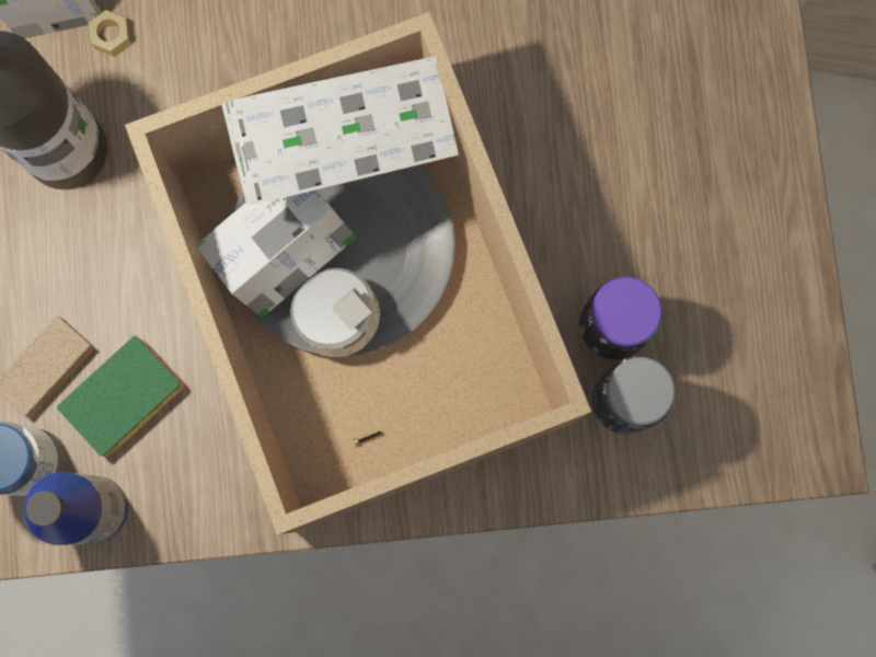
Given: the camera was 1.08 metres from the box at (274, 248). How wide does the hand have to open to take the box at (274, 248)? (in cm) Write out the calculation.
Depth = 108.0 cm (your figure)
Edge pixels: (225, 284), (324, 200)
Size in the image = √((324 - 225)² + (284 - 200)²) = 130 px
Focal length ≈ 1370 px
Physical size = depth × size in the image / focal length = 108.0 × 130 / 1370 = 10.2 cm
